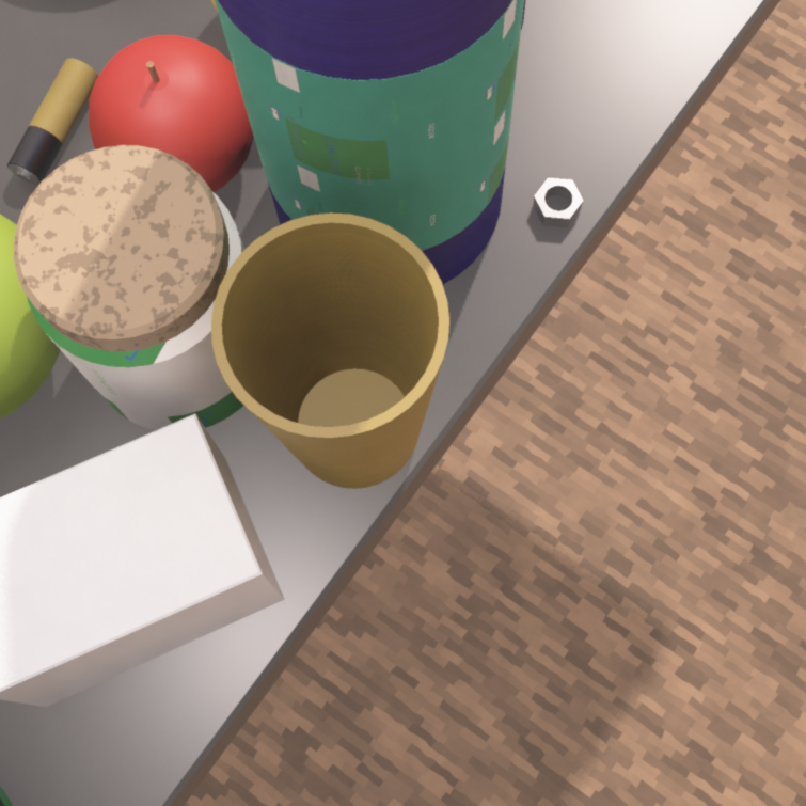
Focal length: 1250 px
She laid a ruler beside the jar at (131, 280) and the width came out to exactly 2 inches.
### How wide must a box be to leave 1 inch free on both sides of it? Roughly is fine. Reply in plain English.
That would be 4 inches.

